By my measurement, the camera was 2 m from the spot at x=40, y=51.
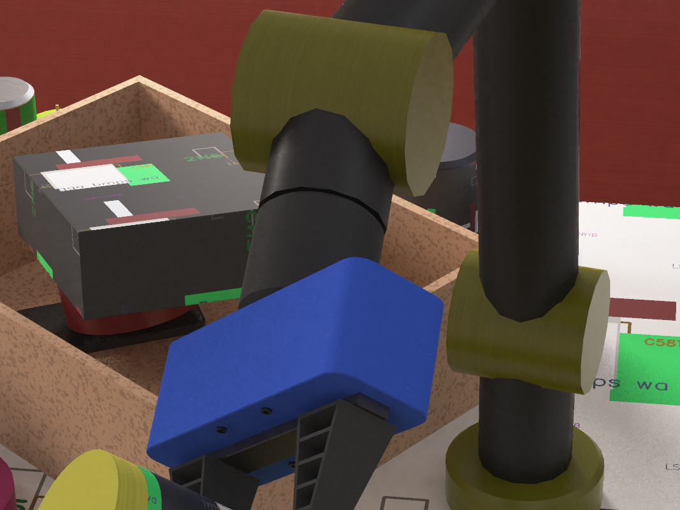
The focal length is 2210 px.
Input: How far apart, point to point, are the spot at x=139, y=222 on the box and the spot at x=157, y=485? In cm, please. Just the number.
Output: 52.3
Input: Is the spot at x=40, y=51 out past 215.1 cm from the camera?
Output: no
